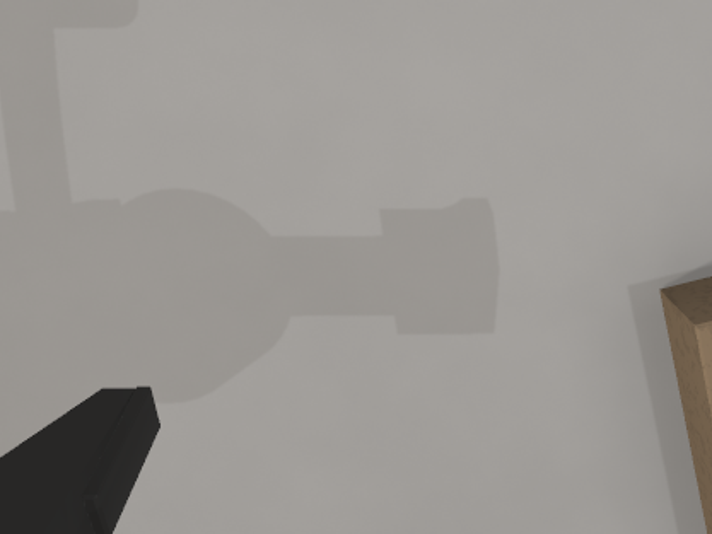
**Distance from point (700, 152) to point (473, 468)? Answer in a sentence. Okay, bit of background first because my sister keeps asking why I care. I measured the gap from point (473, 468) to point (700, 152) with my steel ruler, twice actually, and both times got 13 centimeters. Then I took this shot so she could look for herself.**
The 3D distance between point (473, 468) and point (700, 152) comes to 13 centimeters.

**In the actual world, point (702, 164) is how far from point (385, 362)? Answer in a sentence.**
A string stretched from point (702, 164) to point (385, 362) would measure 12.1 centimeters.

